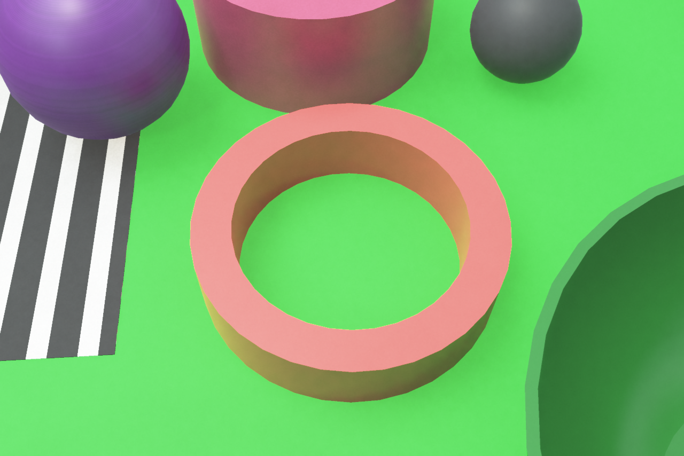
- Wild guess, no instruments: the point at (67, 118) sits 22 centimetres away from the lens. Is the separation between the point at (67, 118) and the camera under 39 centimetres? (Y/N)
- Y
